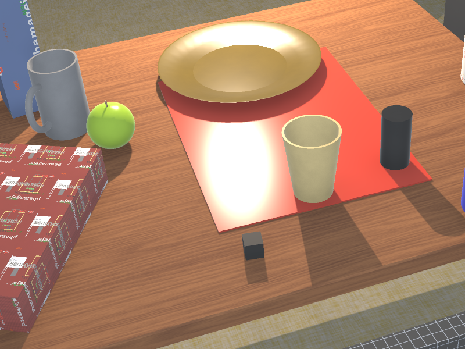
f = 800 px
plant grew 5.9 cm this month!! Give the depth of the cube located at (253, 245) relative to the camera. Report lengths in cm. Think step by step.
Real span ≈ 2.4 cm
Edges: (243, 247), (263, 244)
Span in the image = √((263 - 243)² + (247 - 244)²) = 20 px
Distance = focal length · real span / span in the image = 800 · 2.4 / 20 = 96.0 cm
